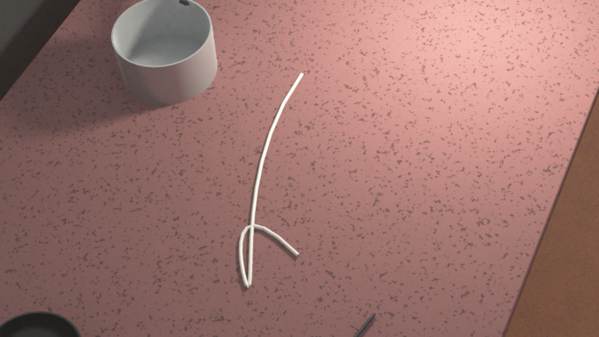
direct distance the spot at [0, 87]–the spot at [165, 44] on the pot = 0.36 meters
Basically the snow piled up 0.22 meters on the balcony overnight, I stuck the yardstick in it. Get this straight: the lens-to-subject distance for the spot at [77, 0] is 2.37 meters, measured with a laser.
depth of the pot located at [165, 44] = 2.06 meters
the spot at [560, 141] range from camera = 1.87 meters
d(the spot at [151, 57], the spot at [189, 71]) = 0.14 meters
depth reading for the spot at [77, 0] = 2.37 meters
